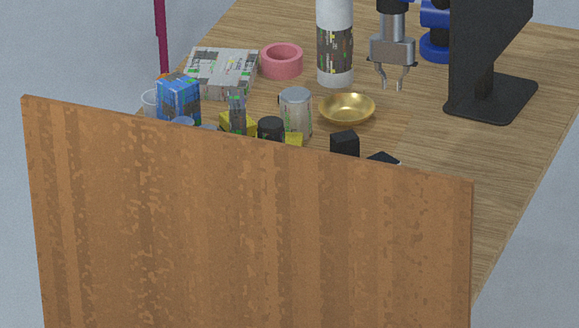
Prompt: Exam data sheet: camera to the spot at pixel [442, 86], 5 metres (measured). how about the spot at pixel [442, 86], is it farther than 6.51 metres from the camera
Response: No.

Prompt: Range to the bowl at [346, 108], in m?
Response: ~4.91 metres.

